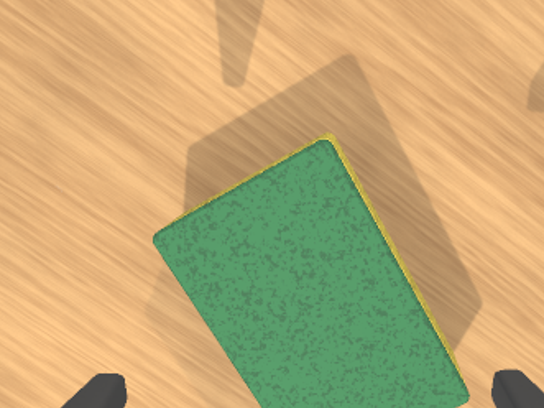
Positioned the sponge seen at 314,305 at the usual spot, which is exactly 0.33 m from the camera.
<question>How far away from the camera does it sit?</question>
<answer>0.33 m</answer>
